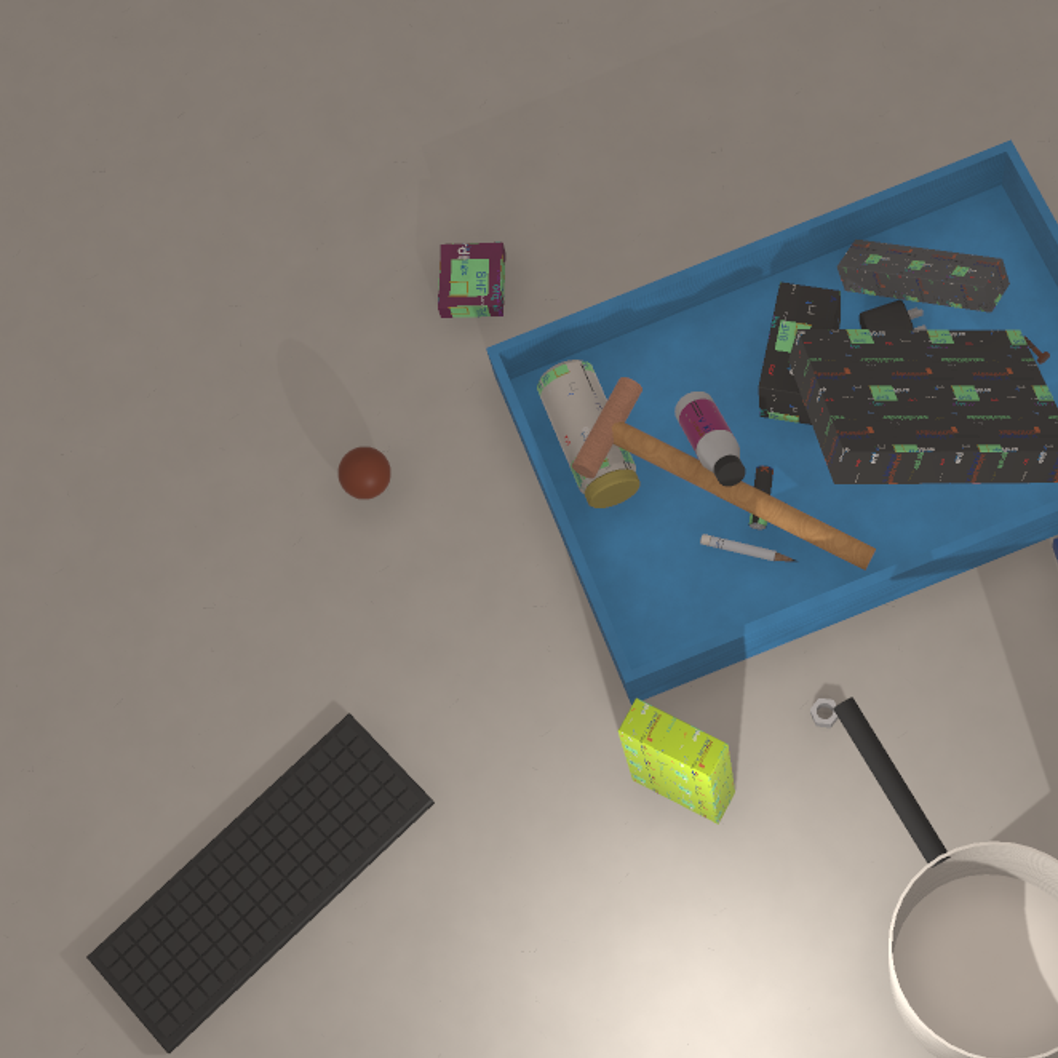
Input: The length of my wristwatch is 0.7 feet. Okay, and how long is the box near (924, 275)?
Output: 0.6 feet
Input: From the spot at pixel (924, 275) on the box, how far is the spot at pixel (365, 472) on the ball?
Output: 2 feet
